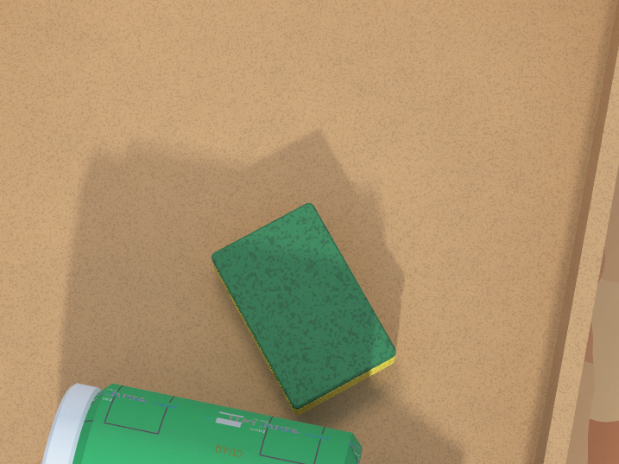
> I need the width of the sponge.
My estimate is 63 mm.
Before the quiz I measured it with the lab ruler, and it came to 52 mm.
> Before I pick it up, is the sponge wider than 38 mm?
yes
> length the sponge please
It's 81 mm long.
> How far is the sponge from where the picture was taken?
Depth: 856 mm.
